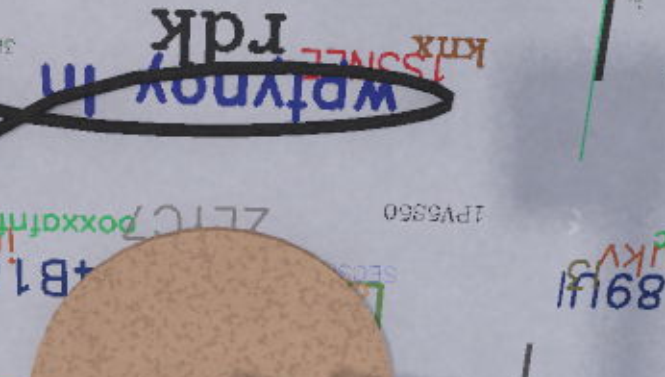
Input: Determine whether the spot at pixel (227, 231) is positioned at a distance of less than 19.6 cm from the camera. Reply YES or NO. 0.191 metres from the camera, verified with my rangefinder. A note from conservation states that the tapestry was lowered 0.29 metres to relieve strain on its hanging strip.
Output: YES
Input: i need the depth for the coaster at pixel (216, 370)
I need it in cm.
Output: around 19.9 cm
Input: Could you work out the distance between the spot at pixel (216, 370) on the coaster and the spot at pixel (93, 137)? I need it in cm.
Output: around 6.7 cm
